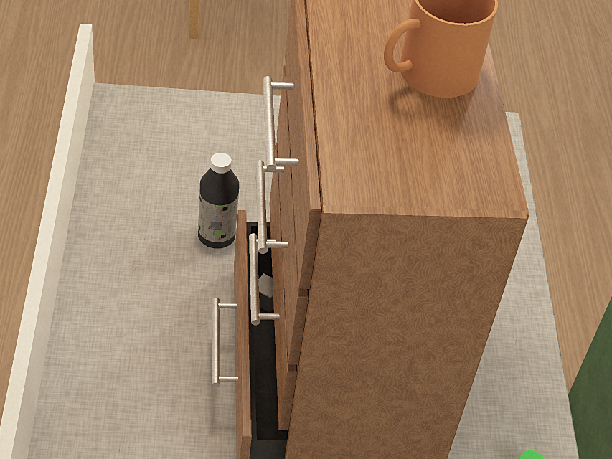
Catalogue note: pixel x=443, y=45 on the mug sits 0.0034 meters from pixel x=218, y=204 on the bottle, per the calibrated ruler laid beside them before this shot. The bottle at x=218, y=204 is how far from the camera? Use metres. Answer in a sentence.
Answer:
I'd say 1.82 meters.
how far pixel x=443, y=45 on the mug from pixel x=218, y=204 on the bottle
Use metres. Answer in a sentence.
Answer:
I think there's been a mix-up: it looks like 0.63 meters, not 0.0034 meters.
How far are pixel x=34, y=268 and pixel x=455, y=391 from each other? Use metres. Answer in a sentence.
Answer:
I'd say 0.62 meters.
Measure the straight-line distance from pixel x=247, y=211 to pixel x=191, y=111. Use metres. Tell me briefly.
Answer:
Roughly 0.25 meters in a straight line.
